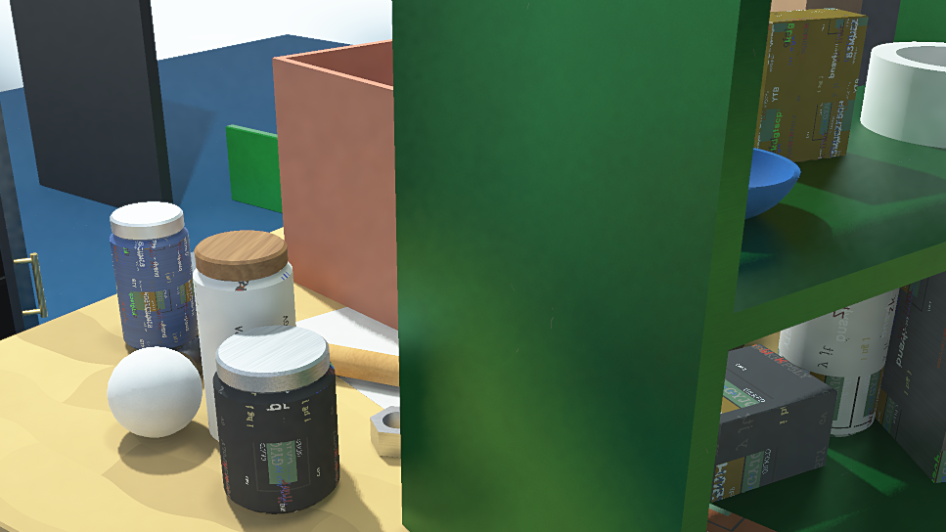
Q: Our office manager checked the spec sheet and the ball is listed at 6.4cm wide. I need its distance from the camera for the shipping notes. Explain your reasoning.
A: Actual span = 6.4 cm, as given
Edge pixels: (108, 392), (202, 392)
Span in pixels = 202 − 108 = 94 px
Focal length ≈ 1070 px
Distance from the camera = focal length × actual span ÷ span in pixels = 1070 × 6.4 ÷ 94 = 72.9 cm
